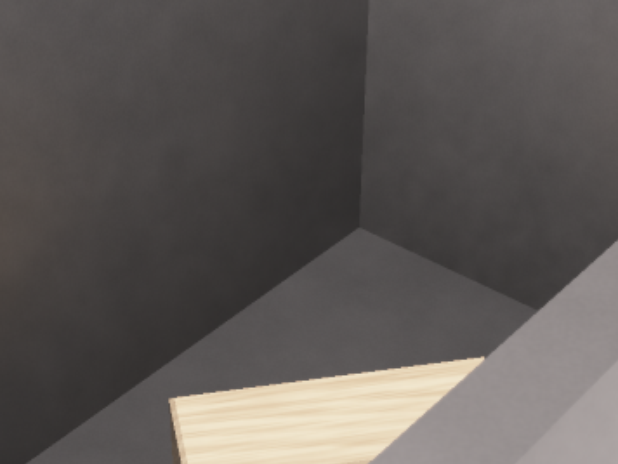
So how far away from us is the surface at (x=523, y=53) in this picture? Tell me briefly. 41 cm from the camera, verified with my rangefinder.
I'll go with the given 41 cm.
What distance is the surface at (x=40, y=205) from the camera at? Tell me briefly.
It's 35.4 cm away.
